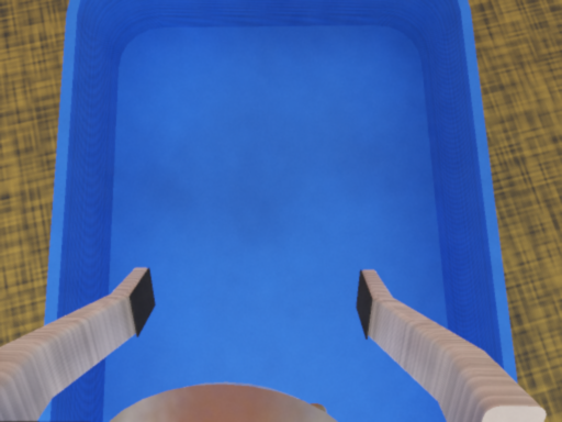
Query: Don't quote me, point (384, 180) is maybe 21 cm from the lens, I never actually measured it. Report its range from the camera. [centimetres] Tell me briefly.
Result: Around 21.1 cm.
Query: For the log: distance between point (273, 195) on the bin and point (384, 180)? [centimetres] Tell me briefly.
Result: About 6.8 cm apart.
